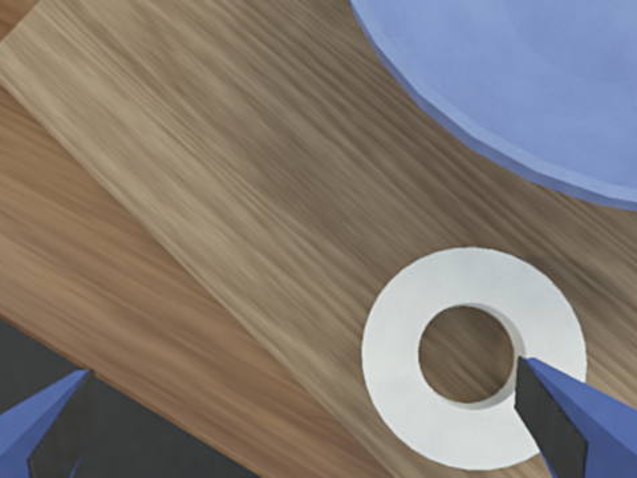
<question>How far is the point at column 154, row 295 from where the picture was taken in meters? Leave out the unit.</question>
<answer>0.221</answer>
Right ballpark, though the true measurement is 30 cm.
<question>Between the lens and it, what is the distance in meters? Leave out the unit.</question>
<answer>0.3</answer>
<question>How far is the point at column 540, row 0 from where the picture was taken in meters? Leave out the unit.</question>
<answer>0.292</answer>
